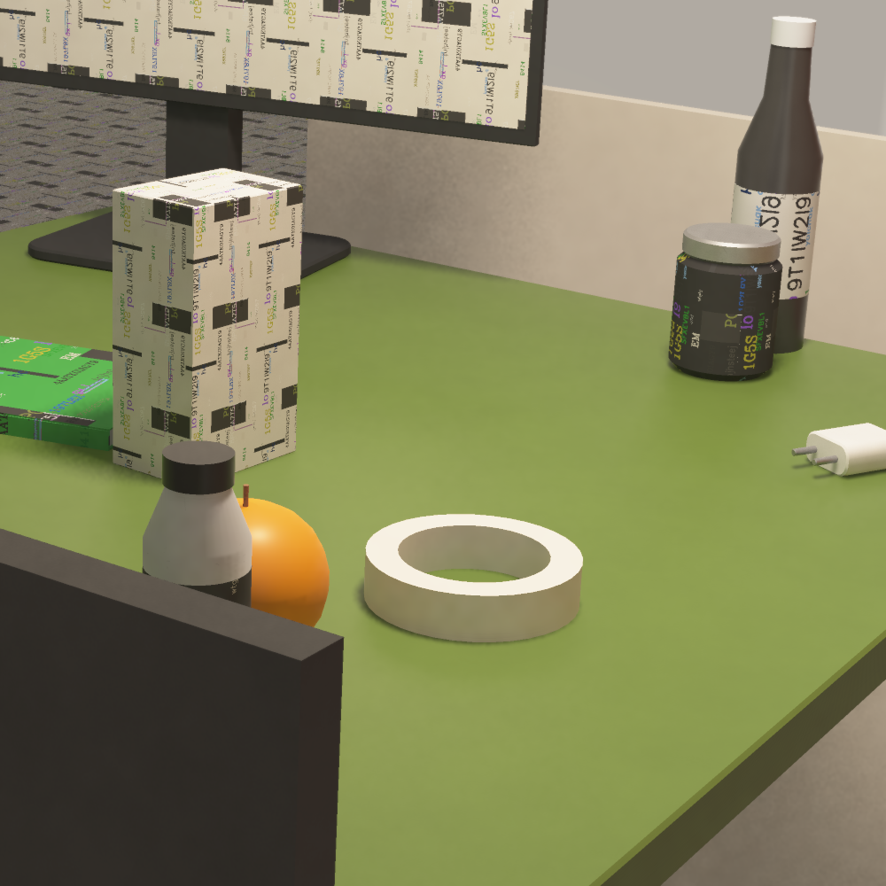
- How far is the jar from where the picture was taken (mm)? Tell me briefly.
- The depth of the jar is 1407 millimeters.
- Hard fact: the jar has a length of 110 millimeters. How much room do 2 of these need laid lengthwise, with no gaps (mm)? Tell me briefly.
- Going by the figure you gave, it's 220 millimeters.
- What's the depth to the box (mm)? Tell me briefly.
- In camera coordinates, the box has a depth of 1163 millimeters.
